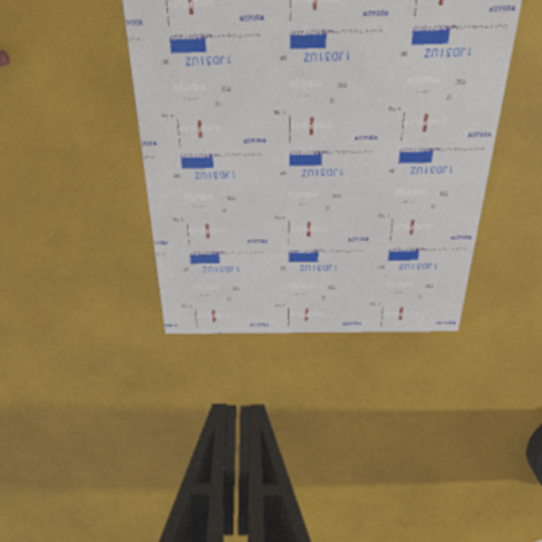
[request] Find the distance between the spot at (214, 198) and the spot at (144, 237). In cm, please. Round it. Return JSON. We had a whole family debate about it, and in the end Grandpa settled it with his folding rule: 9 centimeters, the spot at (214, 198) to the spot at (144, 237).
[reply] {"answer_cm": 9}
